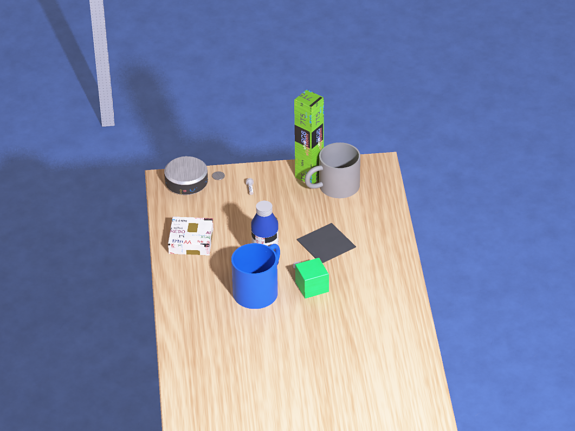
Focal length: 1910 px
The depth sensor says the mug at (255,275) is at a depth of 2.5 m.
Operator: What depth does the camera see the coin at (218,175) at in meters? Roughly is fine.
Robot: Roughly 2.7 m
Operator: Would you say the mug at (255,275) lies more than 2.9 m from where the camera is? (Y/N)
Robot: N
